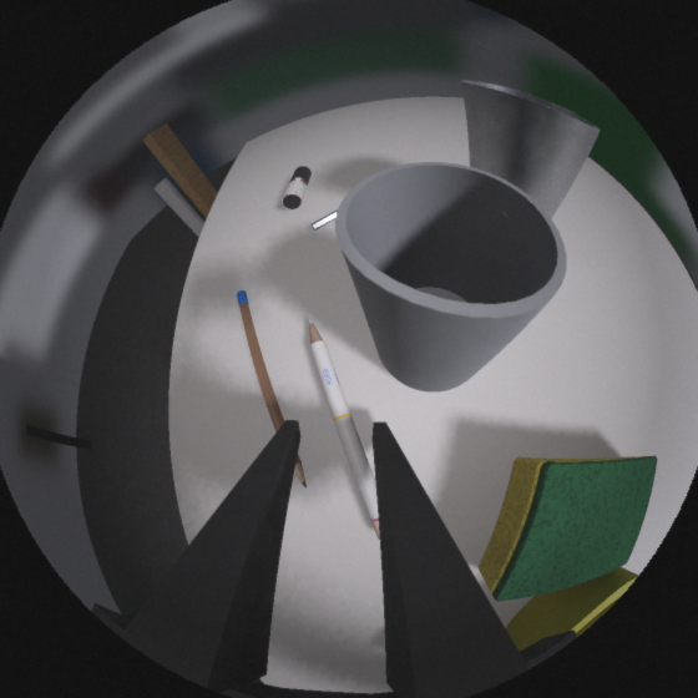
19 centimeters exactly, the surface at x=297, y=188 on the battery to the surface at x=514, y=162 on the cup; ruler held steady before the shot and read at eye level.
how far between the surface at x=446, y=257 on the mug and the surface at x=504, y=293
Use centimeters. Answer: It comes to 3.5 centimeters.
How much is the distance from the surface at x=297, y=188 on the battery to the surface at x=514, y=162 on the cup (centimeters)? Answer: 19 centimeters
